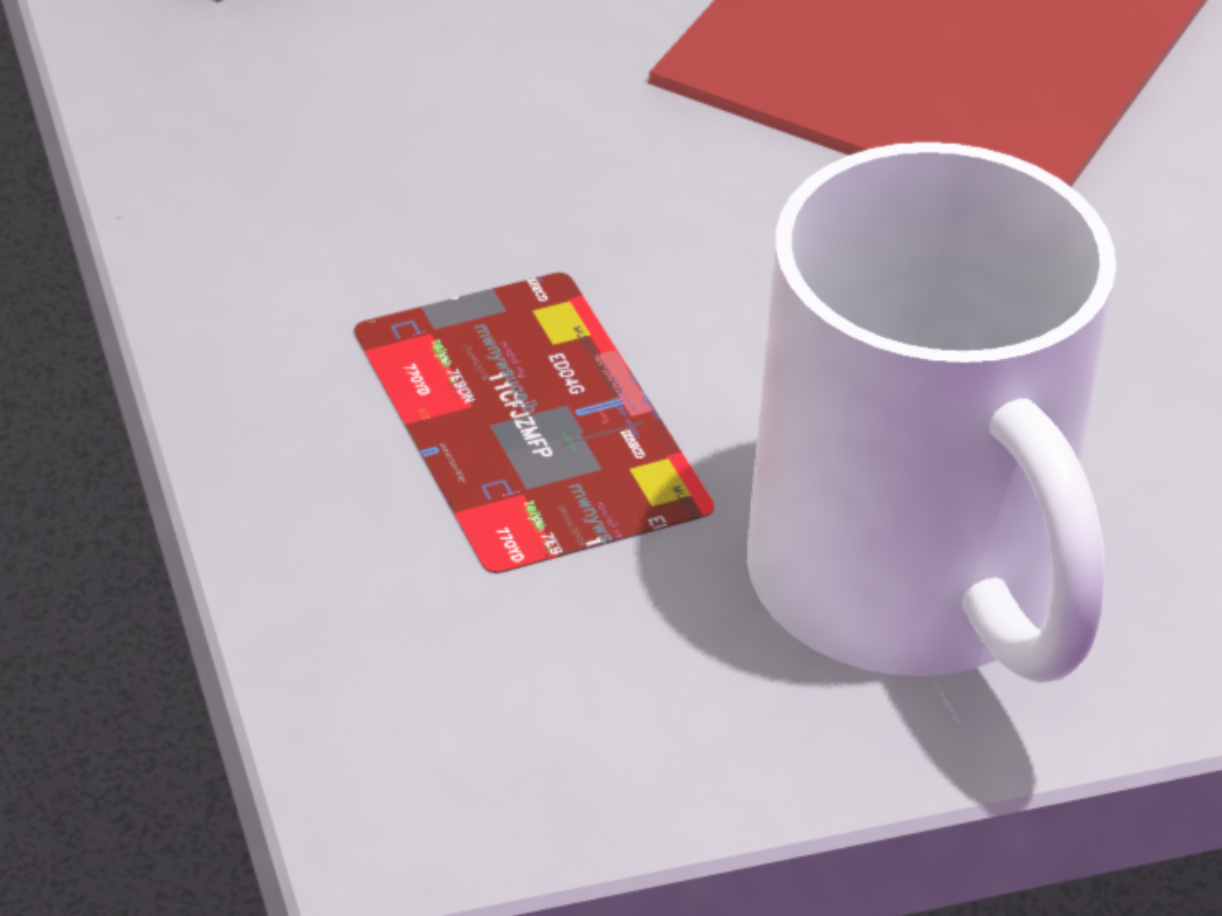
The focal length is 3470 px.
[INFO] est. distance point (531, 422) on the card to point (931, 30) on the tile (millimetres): 175
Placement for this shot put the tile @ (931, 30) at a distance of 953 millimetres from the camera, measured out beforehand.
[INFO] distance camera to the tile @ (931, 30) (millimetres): 953
